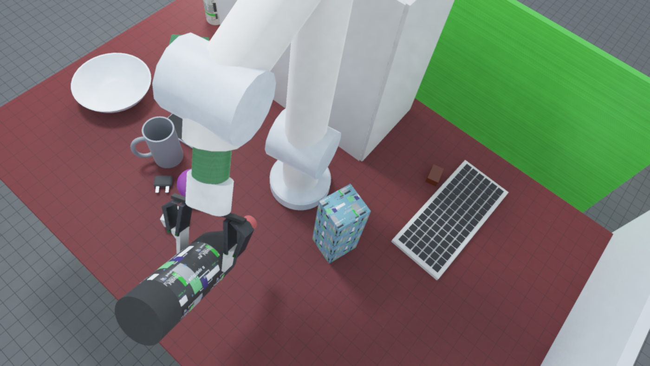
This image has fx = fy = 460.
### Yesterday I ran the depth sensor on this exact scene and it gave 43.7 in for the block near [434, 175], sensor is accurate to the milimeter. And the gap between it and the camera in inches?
43.7 in.

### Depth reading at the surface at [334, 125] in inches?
43.1 in.

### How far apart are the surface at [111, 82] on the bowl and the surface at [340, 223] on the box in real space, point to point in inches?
29.5 in.

